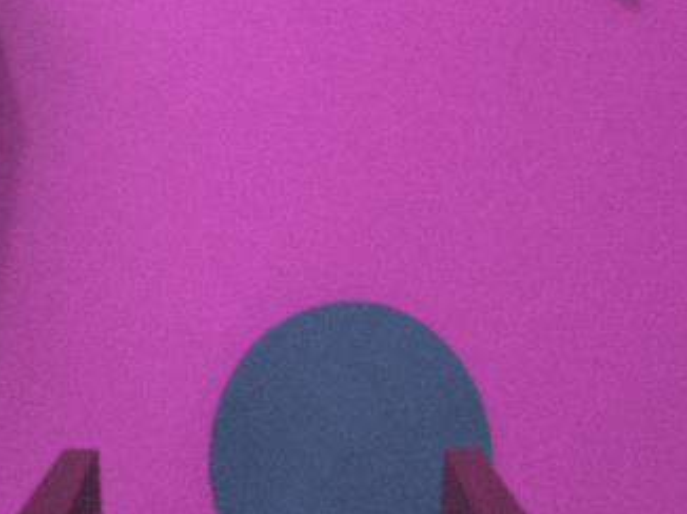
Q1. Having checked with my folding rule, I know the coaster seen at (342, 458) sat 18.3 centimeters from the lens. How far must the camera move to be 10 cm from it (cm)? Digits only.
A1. 8.3

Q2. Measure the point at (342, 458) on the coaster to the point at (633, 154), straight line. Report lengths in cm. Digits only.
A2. 16.3

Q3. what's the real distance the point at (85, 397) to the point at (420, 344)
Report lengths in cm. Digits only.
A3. 9.8

